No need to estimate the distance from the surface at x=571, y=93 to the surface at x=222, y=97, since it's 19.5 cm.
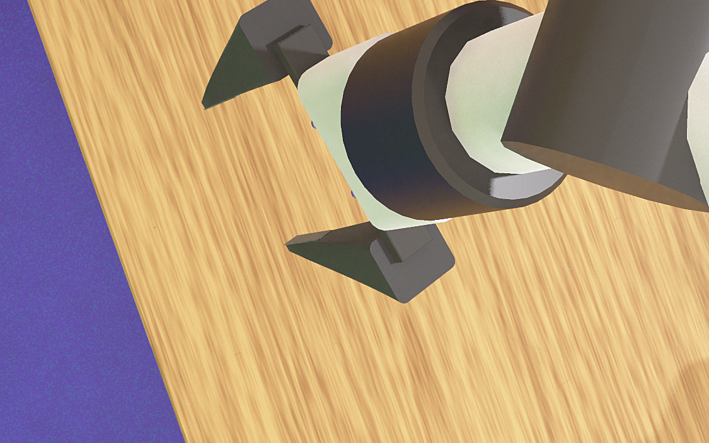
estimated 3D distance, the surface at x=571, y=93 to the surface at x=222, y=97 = 19.5 cm
